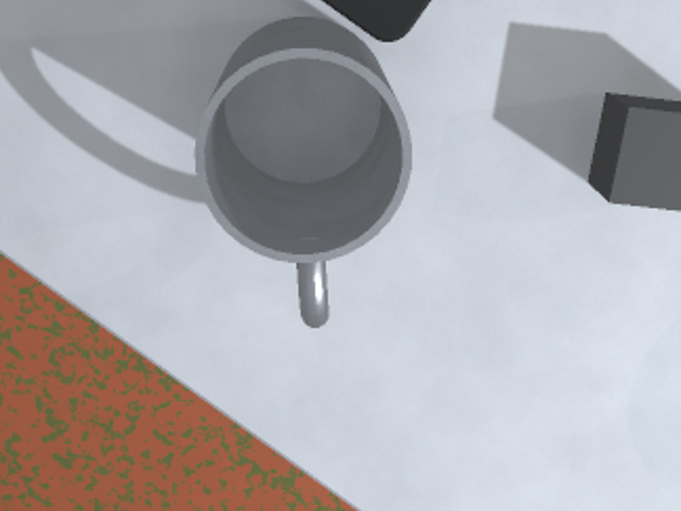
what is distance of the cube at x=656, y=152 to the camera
roughly 46.1 cm
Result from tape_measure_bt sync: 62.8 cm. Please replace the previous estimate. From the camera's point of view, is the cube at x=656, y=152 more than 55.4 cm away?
yep
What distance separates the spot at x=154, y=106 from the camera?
roughly 66.2 cm
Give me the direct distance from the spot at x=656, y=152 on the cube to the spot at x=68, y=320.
roughly 137.2 cm
